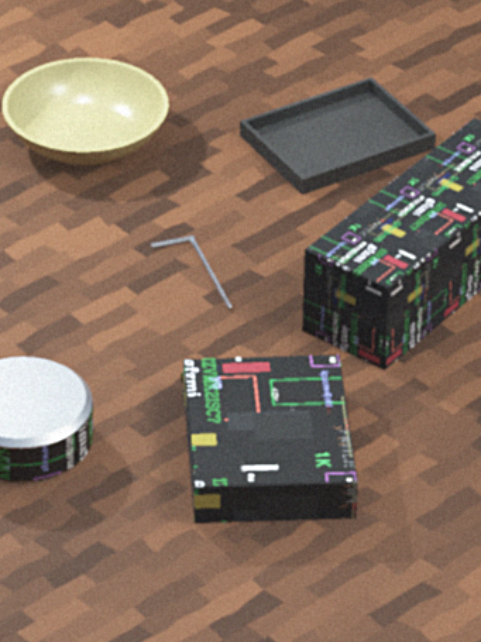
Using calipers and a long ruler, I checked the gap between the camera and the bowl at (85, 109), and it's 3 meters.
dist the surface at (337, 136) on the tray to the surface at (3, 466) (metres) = 0.5
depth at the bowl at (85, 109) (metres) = 3
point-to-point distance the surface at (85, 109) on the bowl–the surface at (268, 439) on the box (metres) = 0.5
